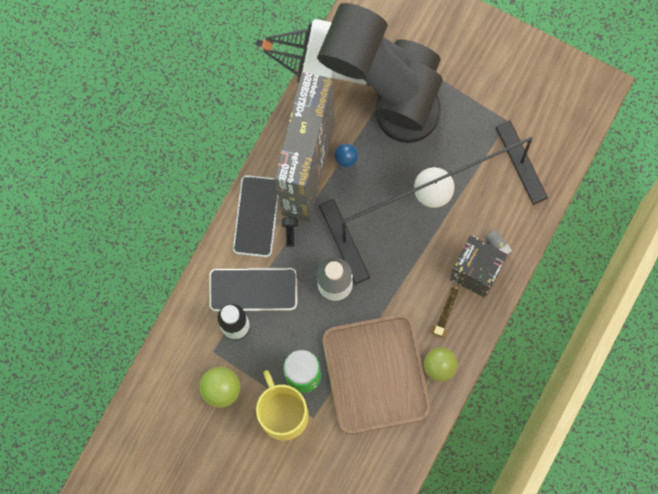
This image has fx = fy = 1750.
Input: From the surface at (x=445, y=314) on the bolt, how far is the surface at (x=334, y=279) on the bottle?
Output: around 0.8 feet
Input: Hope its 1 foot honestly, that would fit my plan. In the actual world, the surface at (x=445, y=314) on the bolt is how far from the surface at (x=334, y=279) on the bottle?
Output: around 0.8 feet
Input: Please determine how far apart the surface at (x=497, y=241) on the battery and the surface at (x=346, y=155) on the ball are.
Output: around 1 foot
